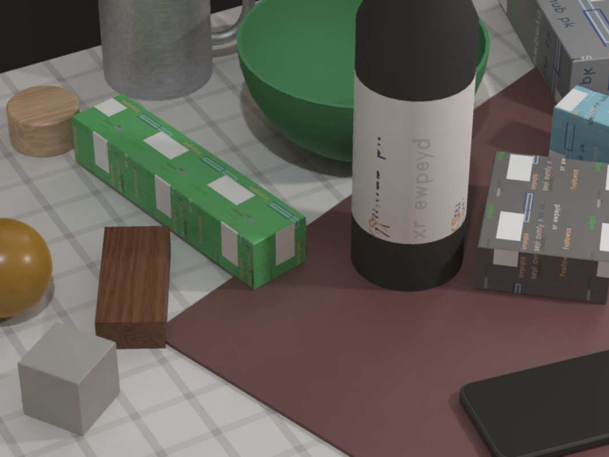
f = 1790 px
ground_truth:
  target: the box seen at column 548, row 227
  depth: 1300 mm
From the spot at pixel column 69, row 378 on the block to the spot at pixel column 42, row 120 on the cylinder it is 326 mm.
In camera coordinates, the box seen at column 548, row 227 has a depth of 1300 mm.
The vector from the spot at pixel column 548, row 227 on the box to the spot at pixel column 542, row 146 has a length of 166 mm.
